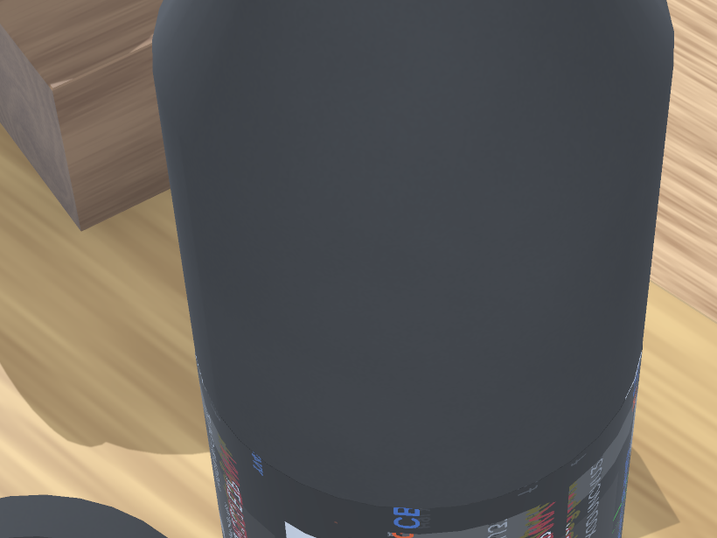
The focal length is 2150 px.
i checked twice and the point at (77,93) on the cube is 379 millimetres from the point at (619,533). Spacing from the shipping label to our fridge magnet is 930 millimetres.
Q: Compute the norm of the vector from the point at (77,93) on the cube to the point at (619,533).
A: The 3D distance between the point at (77,93) on the cube and the point at (619,533) comes to 379 millimetres.
